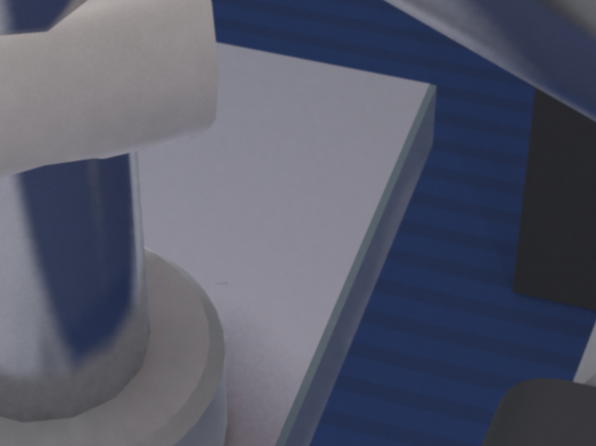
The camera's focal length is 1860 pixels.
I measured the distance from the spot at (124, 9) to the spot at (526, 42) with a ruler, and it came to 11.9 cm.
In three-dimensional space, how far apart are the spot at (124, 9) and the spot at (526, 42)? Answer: 11.9 cm
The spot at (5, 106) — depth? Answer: 49.9 cm
